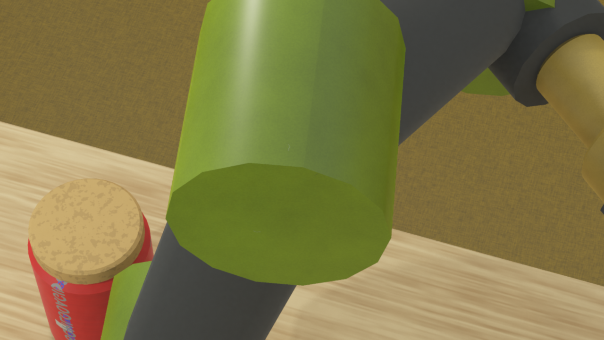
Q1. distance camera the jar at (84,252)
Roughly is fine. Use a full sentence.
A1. Relative to the camera, the jar at (84,252) sits at a depth of 0.85 meters.

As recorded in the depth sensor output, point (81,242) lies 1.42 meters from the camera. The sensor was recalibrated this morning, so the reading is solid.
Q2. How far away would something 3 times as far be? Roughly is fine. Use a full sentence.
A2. Going by the figure you gave, it's 4.26 meters.

